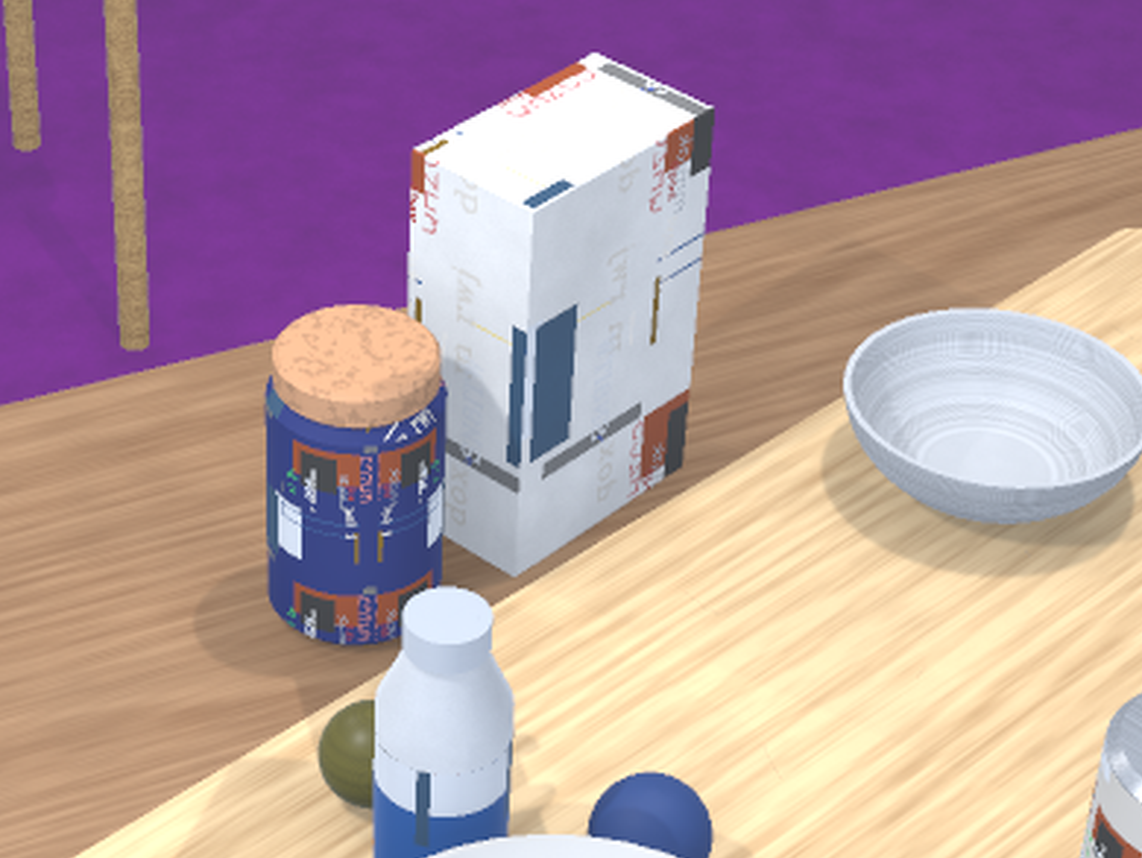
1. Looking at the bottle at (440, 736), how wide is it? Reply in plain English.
45 millimetres, roughly.
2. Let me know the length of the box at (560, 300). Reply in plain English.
Maybe 199 millimetres.
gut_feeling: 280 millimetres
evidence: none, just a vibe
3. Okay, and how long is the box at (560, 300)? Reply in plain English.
199 millimetres.
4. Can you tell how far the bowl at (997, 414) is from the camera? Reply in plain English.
The bowl at (997, 414) sits about 1336 millimetres away.
